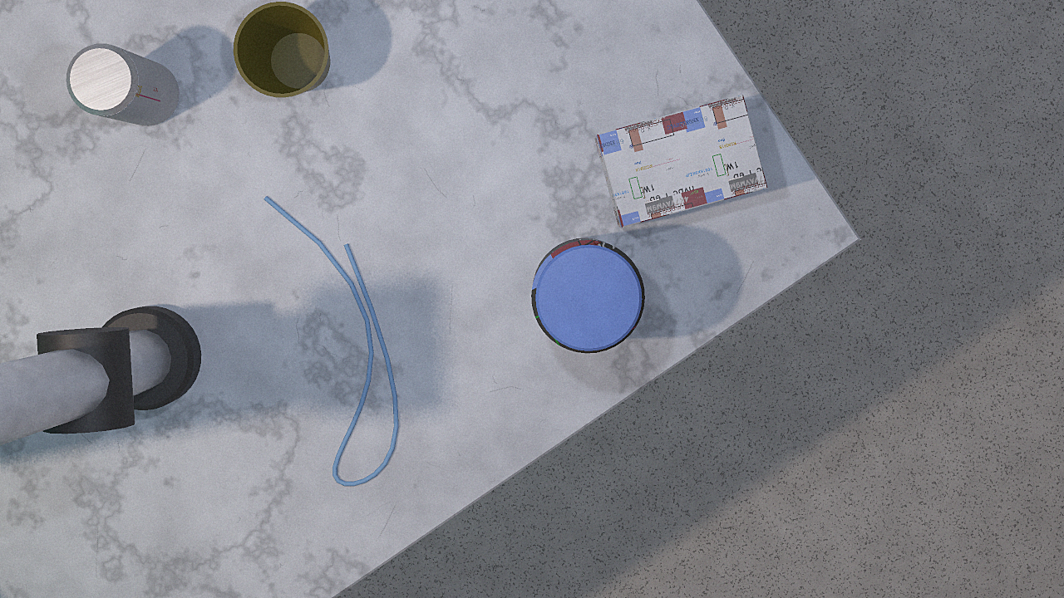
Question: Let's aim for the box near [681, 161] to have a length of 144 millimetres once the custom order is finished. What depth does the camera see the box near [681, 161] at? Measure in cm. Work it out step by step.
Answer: True size ≈ 12.0 cm
Endpoints: (606, 181), (755, 141)
Size in pixels = √((755 − 606)² + (181 − 141)²) = 154 px
Focal length ≈ 1510 px
Depth = focal length × true size ÷ size in pixels = 1510 × 12.0 ÷ 154 = 117.7 cm
